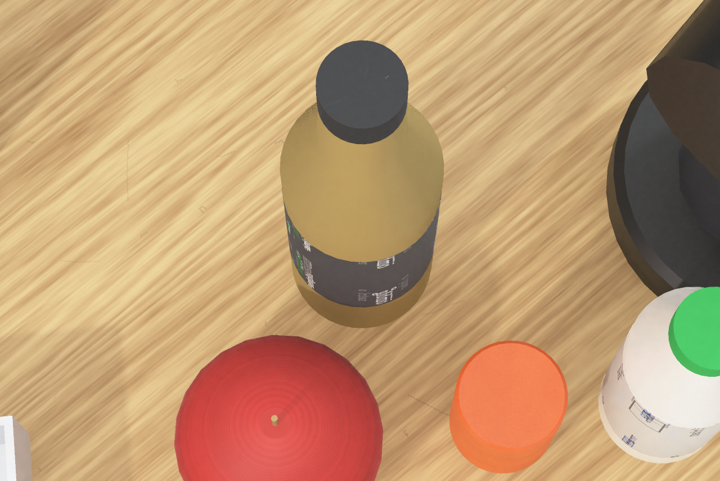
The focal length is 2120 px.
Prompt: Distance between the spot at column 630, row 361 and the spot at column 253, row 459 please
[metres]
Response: ~0.148 m

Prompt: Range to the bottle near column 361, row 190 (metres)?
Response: ~0.737 m

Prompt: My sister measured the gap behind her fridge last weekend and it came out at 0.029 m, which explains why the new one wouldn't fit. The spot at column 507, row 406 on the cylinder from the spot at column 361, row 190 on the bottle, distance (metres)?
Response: ~0.136 m

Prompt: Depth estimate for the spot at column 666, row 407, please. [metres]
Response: ~0.785 m

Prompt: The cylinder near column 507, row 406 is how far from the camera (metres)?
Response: ~0.83 m

